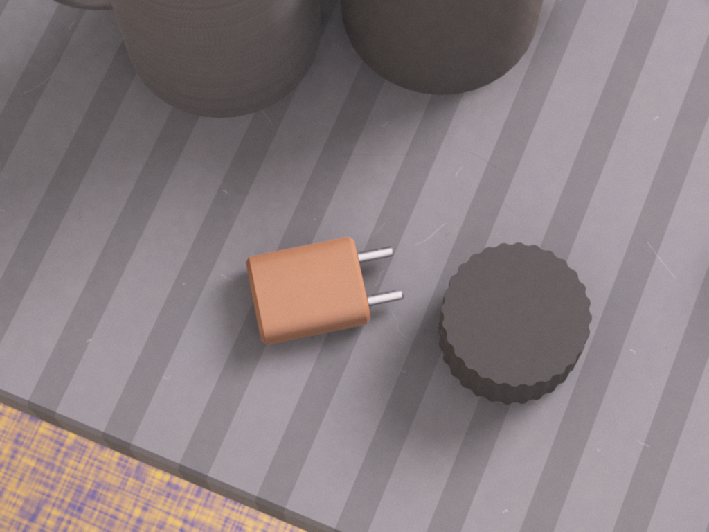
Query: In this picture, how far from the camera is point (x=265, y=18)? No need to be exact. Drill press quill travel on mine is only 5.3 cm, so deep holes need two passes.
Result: 58 cm
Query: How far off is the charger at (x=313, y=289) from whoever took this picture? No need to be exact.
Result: 61 cm
